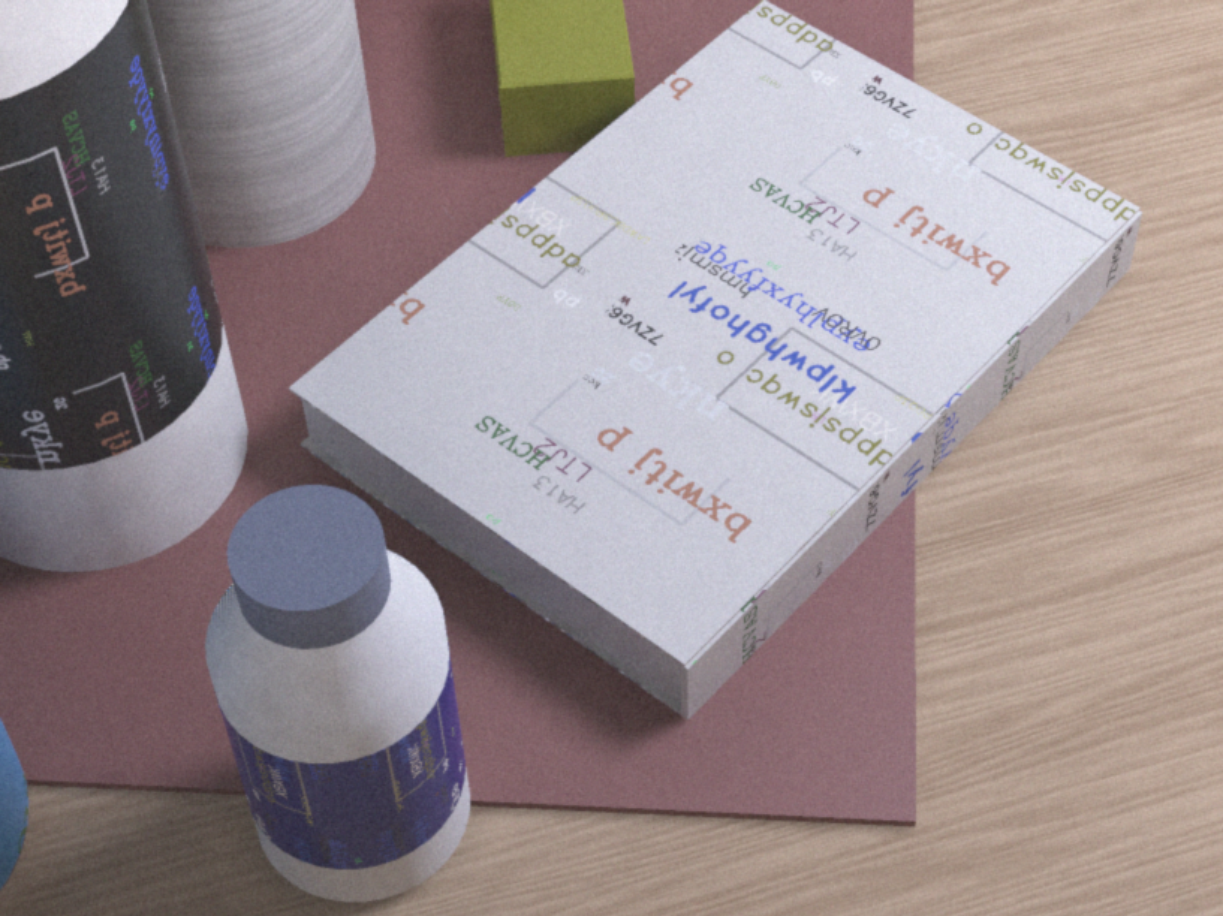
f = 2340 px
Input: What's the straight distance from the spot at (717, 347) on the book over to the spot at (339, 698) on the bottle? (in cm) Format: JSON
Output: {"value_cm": 16.5}
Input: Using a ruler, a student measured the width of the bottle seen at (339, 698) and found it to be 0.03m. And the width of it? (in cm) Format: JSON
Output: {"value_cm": 3}
